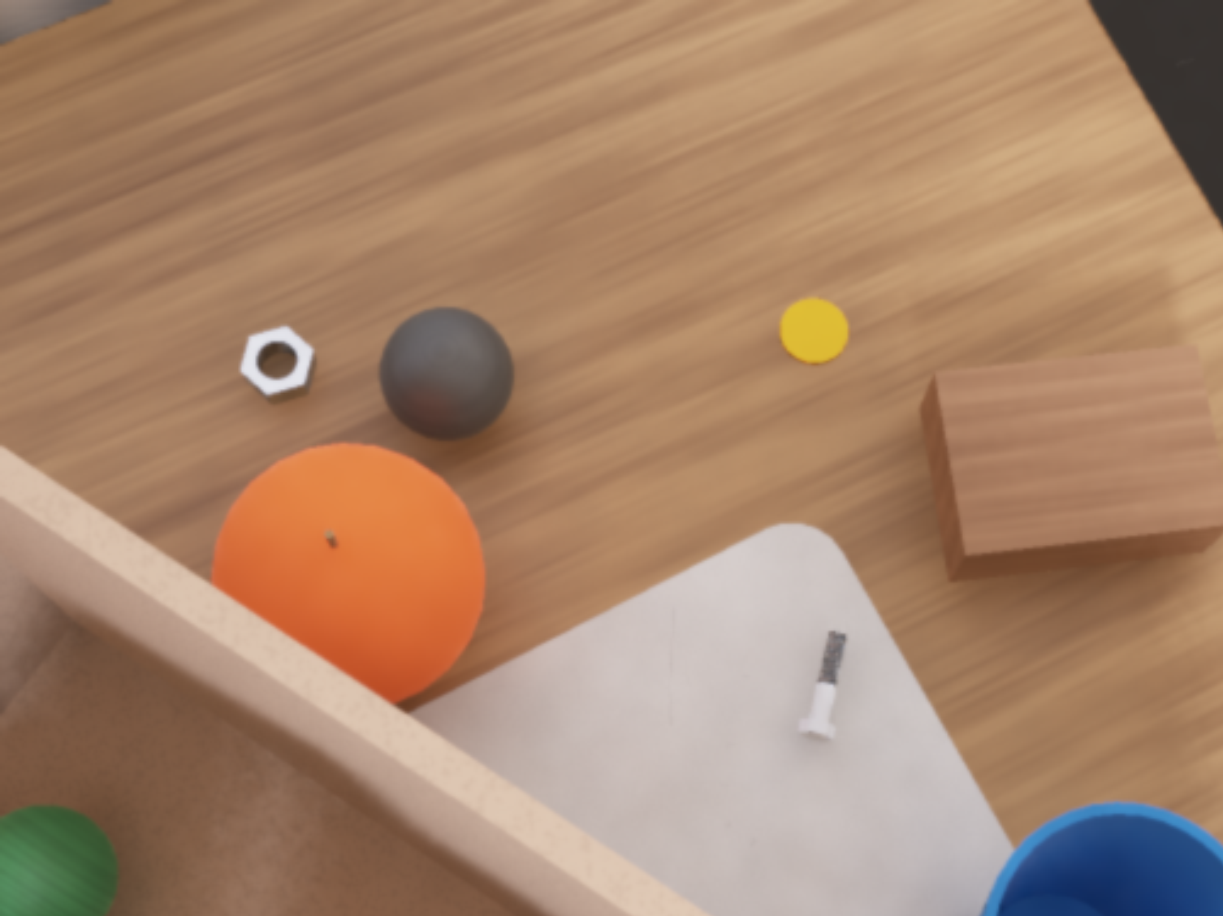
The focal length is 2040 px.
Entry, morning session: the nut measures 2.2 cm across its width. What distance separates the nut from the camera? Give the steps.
Actual span = 2.2 cm (from the question)
Edges: (243, 376), (313, 355)
Apparent span = √((313 - 243)² + (376 - 355)²) = 73 px
Depth = focal length · actual span / apparent span = 2040 · 2.2 / 73 = 61.5 cm
